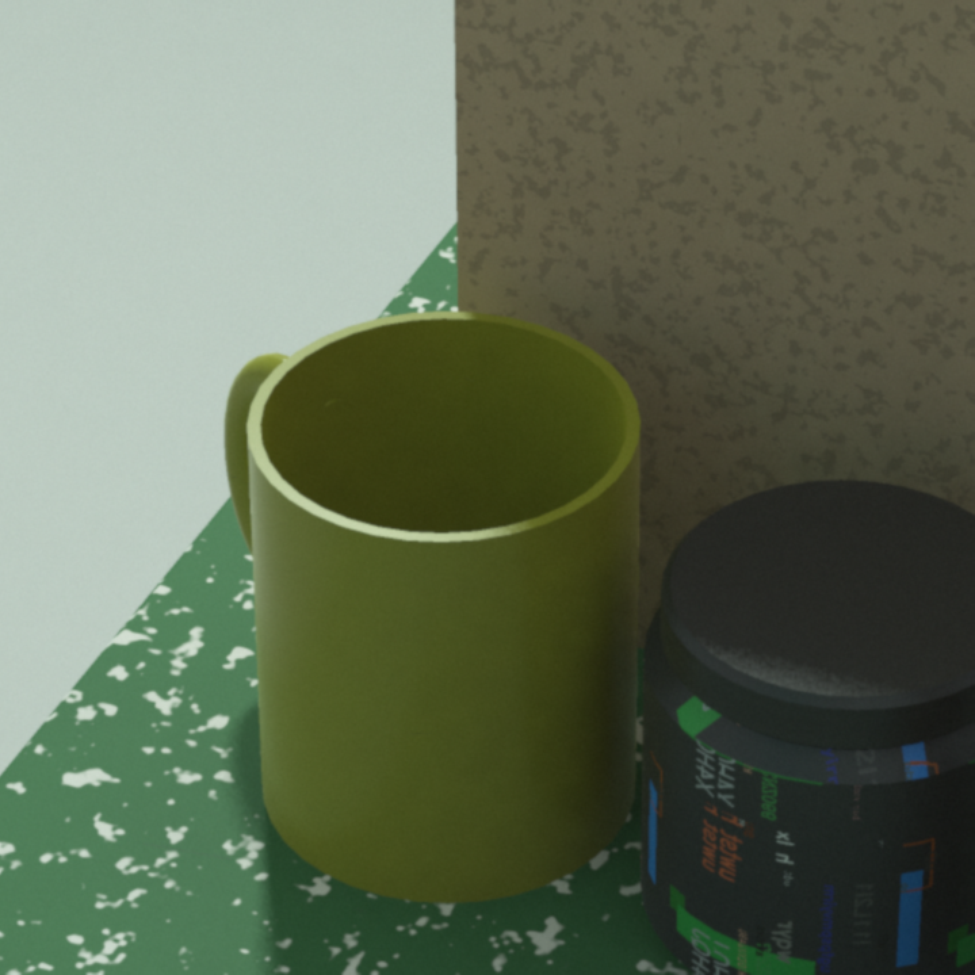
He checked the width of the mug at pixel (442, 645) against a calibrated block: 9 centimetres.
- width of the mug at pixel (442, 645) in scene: 9 centimetres
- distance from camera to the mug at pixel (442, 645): 120 centimetres
